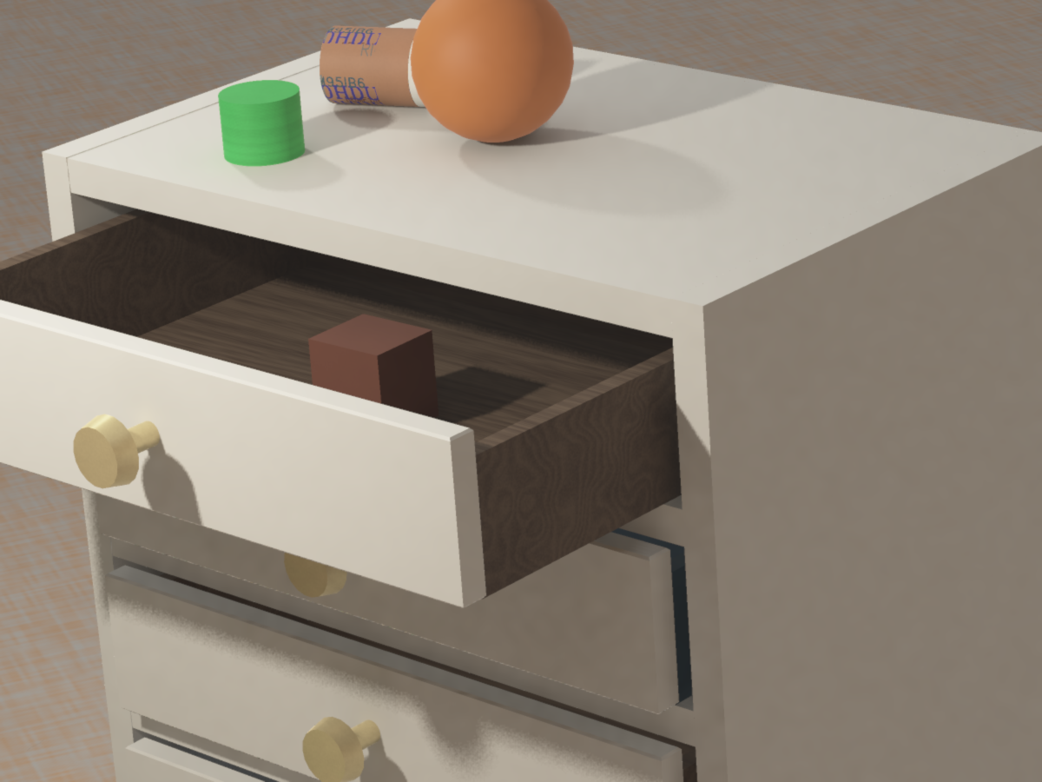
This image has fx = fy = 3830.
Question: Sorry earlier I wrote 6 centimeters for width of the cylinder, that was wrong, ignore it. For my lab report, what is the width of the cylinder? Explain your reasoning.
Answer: Distance ≈ 156.2 cm
Edges: (222, 127), (301, 119)
Span in pixels = √((301 − 222)² + (127 − 119)²) = 79 px
Physical span = distance × span in pixels / focal length = 156.2 × 79 / 3830 = 3.2 cm
